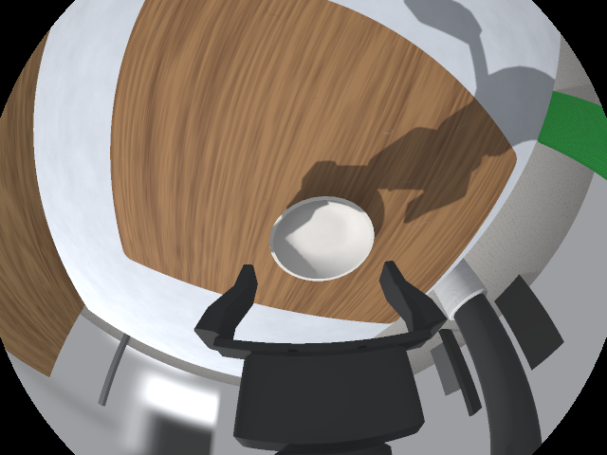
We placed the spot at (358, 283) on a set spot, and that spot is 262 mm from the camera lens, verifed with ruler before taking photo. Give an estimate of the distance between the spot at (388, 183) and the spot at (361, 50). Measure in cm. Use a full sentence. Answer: The spot at (388, 183) and the spot at (361, 50) are 12.8 cm apart.
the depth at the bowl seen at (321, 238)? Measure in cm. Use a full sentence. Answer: The bowl seen at (321, 238) has a depth from the camera of 21.2 cm.
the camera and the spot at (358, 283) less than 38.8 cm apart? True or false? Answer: True.
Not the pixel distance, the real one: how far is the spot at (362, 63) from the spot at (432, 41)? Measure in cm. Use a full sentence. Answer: Between the spot at (362, 63) and the spot at (432, 41), the distance is 8.5 cm.
